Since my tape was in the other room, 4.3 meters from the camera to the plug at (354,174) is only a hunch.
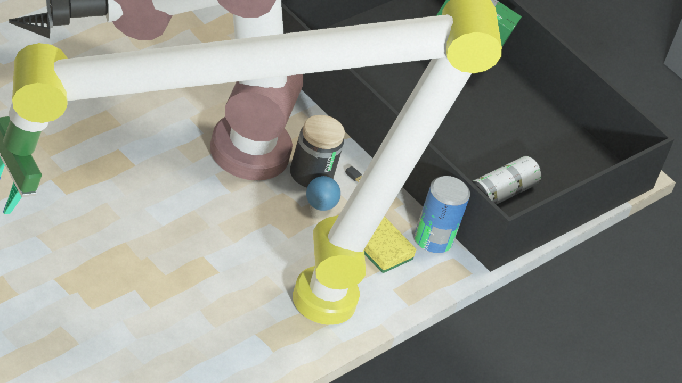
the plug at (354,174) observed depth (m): 4.14
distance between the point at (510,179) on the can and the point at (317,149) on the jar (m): 0.34
